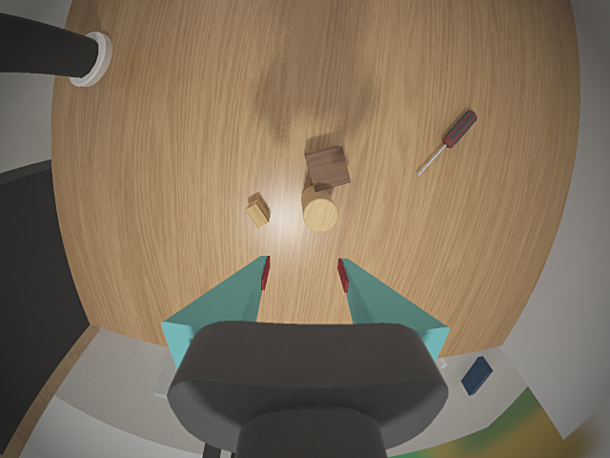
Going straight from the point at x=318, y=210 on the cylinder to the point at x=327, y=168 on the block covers 0.05 m.
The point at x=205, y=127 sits 0.29 m from the camera.
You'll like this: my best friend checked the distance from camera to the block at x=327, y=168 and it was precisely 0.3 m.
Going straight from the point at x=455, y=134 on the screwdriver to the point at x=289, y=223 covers 0.29 m.
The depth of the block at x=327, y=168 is 0.3 m.
